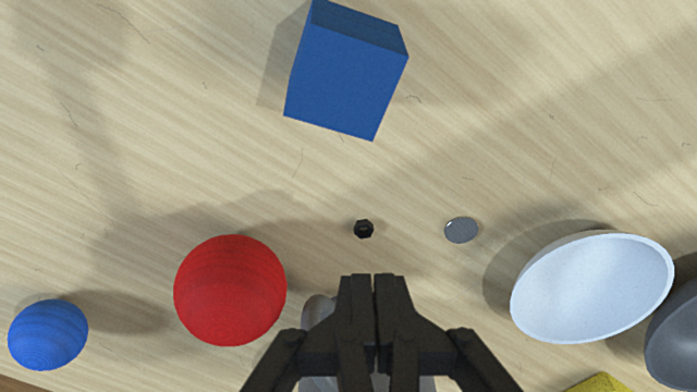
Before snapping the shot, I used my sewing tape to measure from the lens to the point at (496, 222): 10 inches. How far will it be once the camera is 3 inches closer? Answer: 7 inches
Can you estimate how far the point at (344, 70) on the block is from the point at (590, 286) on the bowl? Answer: around 8 inches
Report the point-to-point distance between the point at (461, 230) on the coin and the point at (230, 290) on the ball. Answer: around 5 inches
